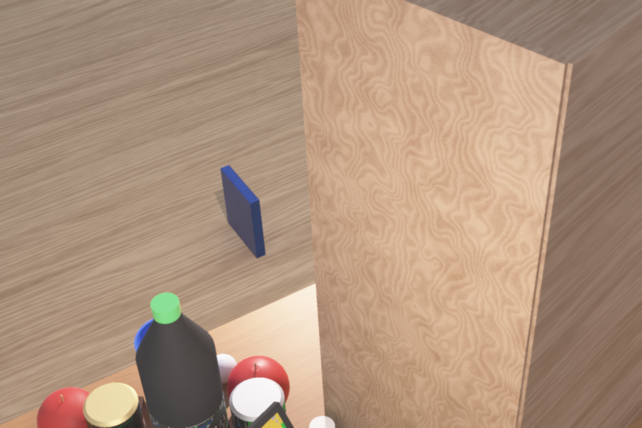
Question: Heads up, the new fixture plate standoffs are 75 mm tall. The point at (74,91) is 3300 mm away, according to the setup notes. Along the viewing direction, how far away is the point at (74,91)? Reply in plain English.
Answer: Along the camera's viewing axis, the point at (74,91) is 3300 mm out.

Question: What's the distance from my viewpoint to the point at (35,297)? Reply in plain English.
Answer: Seen from the camera, the point at (35,297) lies at a depth of 2558 mm.

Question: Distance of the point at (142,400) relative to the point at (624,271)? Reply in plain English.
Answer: The distance from the point at (624,271) to the point at (142,400) is 598 mm.

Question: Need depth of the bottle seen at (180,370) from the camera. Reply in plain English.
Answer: Relative to the camera, the bottle seen at (180,370) sits at a depth of 940 mm.

